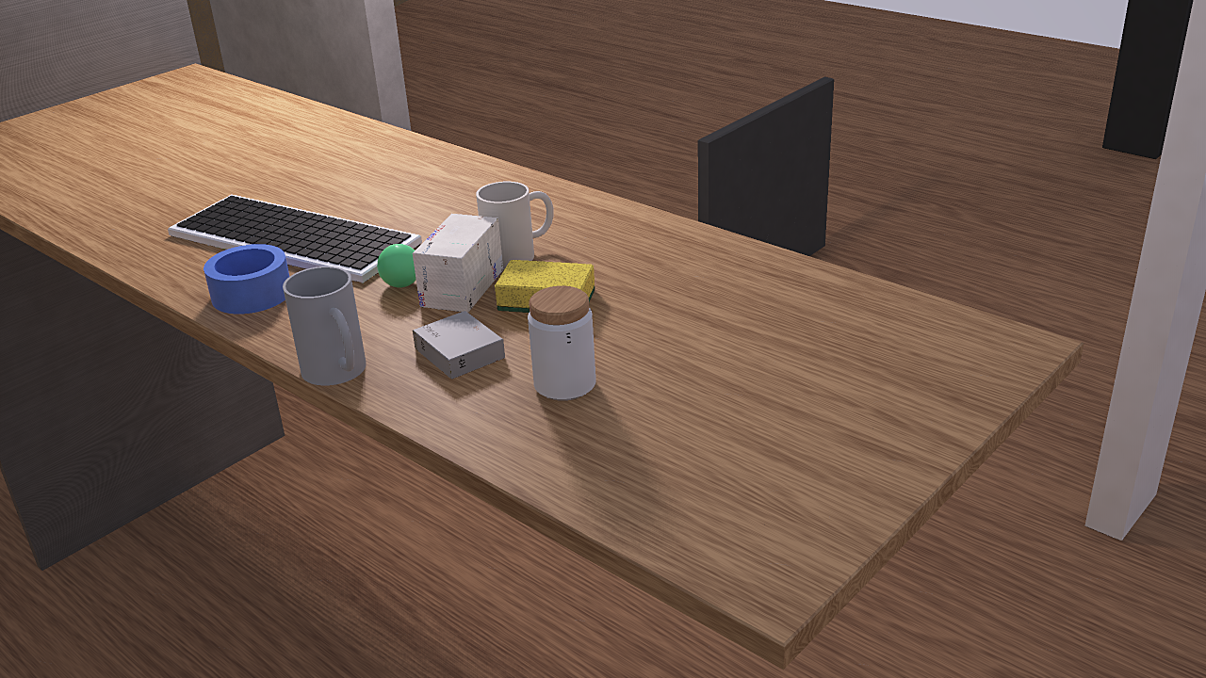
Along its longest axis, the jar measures 0.12 meters.
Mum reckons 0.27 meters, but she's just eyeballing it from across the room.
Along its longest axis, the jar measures 0.12 meters.
